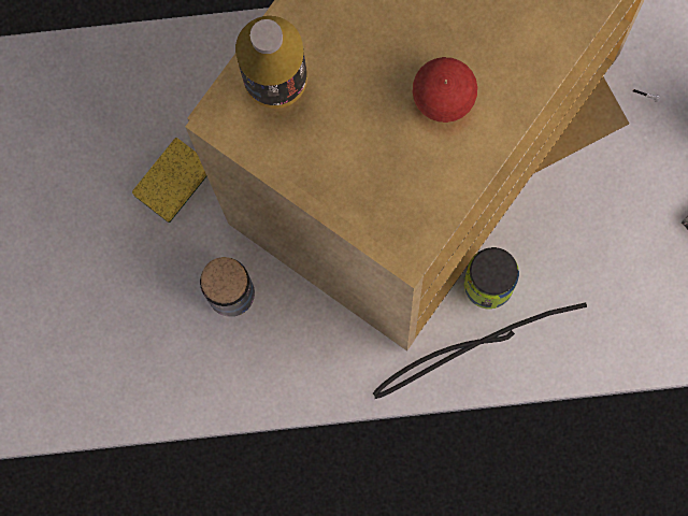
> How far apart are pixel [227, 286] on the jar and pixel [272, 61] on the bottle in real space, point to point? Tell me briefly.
About 0.64 m.
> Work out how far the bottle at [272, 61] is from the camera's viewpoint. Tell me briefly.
Looks like 2.02 m.
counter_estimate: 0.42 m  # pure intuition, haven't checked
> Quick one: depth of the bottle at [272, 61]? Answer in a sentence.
That's 2.02 m.
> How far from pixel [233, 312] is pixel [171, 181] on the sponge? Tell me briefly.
Roughly 0.19 m.
